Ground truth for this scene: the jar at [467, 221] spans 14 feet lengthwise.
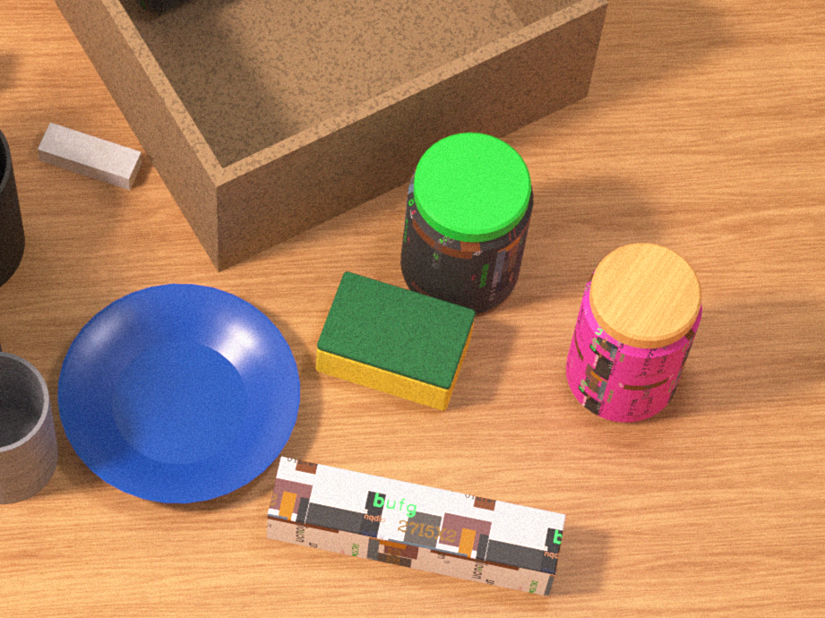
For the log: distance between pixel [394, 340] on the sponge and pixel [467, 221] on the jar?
about 0.3 feet
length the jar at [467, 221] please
That 14 feet doesn't fit this picture. I'd estimate 0.4 feet.
